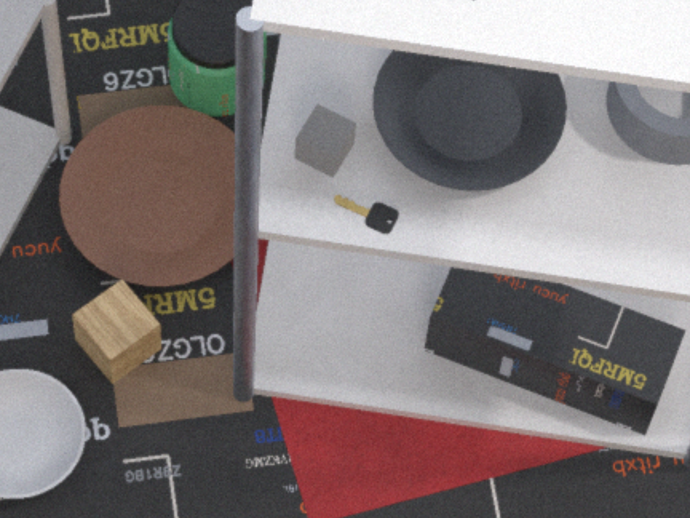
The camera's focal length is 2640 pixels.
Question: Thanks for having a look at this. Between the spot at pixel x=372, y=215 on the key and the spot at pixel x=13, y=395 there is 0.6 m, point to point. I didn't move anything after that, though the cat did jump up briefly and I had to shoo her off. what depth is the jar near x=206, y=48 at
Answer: The distance from the camera to the jar near x=206, y=48 is 3.2 m.

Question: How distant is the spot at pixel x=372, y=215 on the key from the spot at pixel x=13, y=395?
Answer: The straight-line distance between the spot at pixel x=372, y=215 on the key and the spot at pixel x=13, y=395 is 0.6 m.

